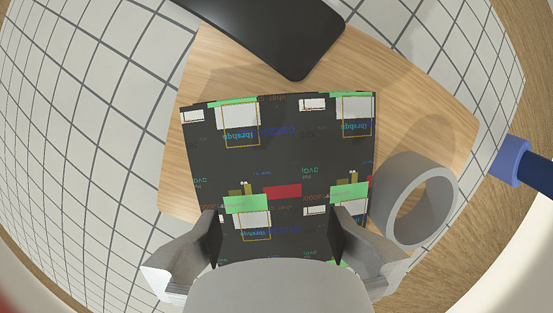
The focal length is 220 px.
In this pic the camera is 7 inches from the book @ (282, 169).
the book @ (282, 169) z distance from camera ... 7 inches
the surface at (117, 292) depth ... 11 inches
